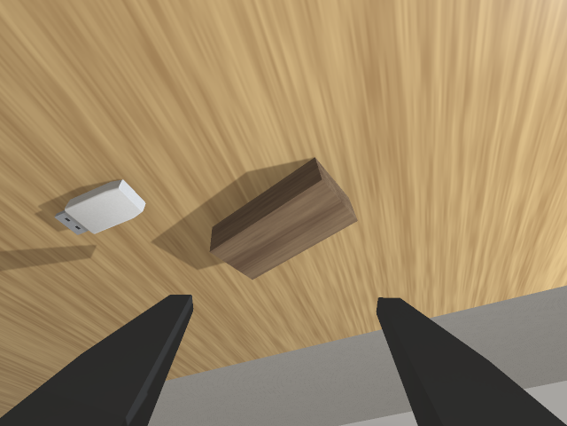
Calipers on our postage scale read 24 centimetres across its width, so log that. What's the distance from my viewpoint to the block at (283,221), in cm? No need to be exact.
Approximately 15 centimetres.
